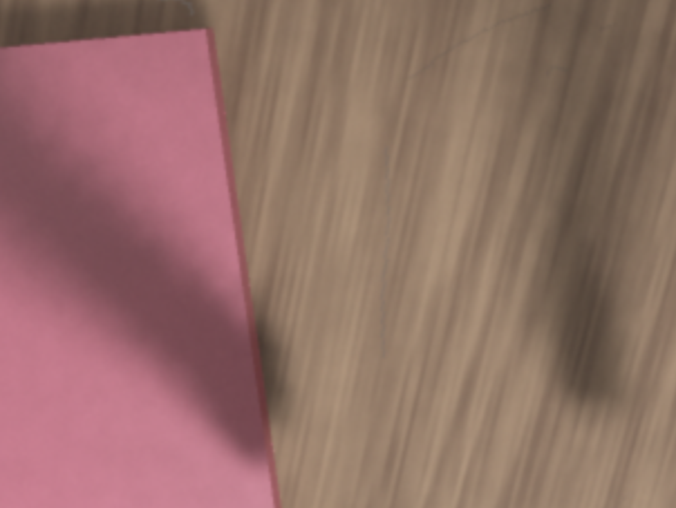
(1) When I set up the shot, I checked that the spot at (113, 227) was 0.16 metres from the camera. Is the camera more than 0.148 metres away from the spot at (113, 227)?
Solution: yes
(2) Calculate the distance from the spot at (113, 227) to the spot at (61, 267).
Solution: 0.01 metres
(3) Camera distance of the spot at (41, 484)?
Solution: 0.171 metres
